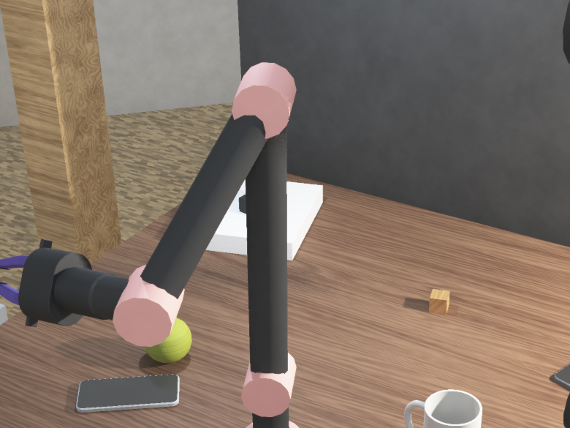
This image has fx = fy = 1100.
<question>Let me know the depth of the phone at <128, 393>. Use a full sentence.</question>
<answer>In camera coordinates, the phone at <128, 393> has a depth of 1.68 m.</answer>
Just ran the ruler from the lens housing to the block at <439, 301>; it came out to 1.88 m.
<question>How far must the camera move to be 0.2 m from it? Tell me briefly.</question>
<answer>Going by the figure you gave, it's 1.68 m.</answer>
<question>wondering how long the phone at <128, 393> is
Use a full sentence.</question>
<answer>The true length of the phone at <128, 393>, not its pixel size, is 0.15 m.</answer>
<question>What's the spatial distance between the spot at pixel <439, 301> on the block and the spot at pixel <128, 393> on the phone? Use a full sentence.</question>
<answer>A straight line from the spot at pixel <439, 301> on the block to the spot at pixel <128, 393> on the phone would be 0.55 m long.</answer>
